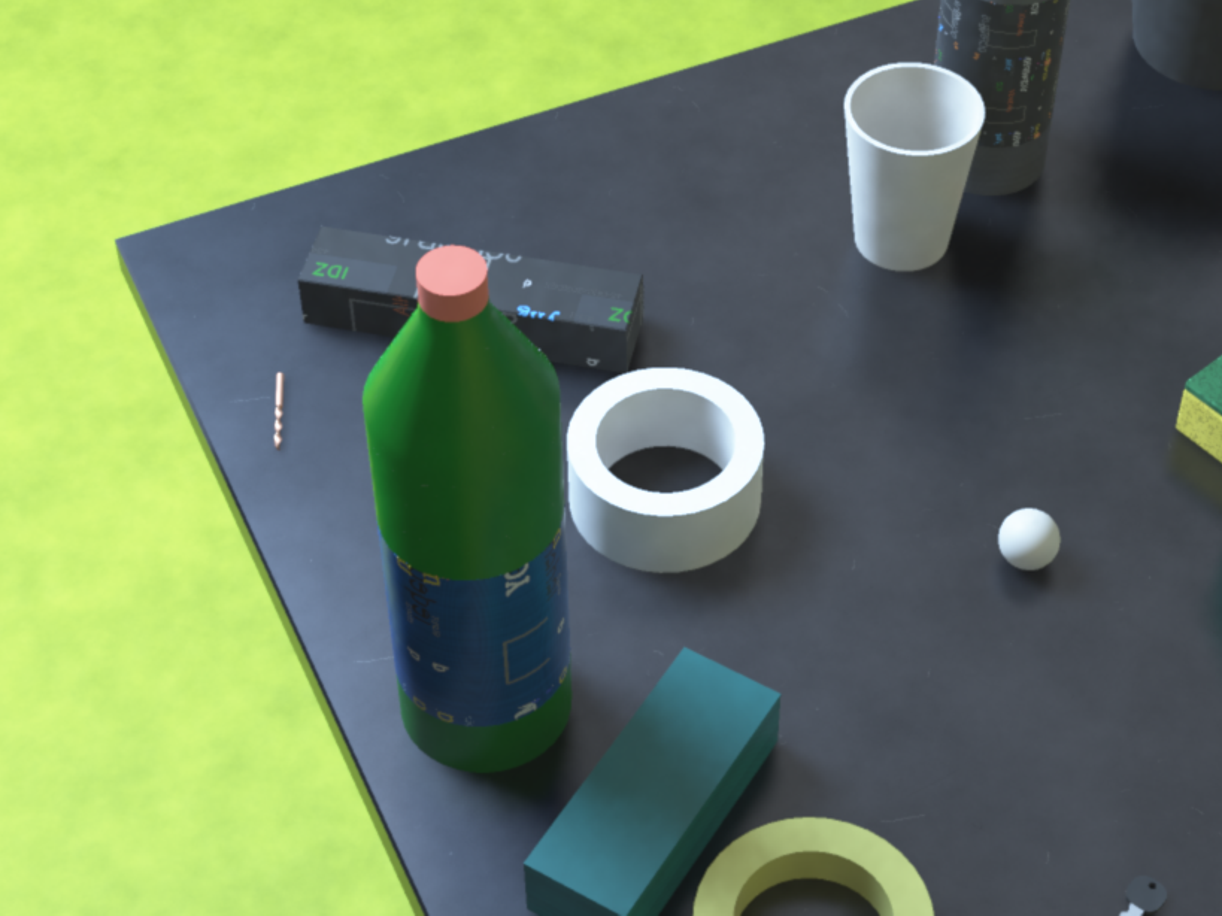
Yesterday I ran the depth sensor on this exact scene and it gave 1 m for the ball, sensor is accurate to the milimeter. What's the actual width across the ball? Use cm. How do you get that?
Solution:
Distance from the camera = 100.0 cm (your figure)
Opposite edges: (1008, 518), (1050, 560)
Apparent span = √((1050 - 1008)² + (560 - 518)²) = 59 px
Focal length ≈ 2510 px
Physical span = distance from the camera · apparent span / focal length = 100.0 · 59 / 2510 = 2.4 cm
